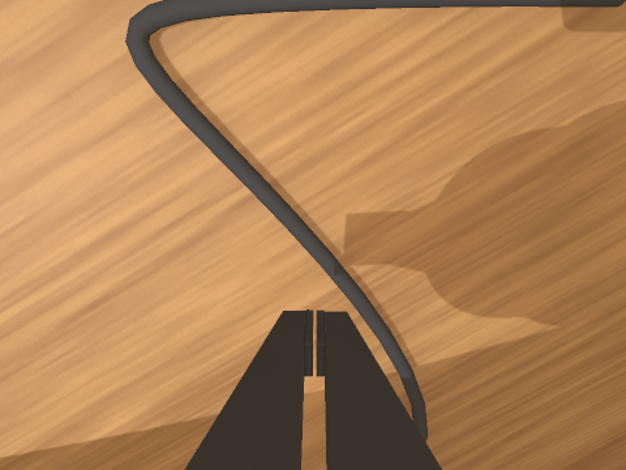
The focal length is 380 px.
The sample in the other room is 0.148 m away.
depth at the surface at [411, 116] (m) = 0.131
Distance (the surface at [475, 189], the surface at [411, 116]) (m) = 0.038
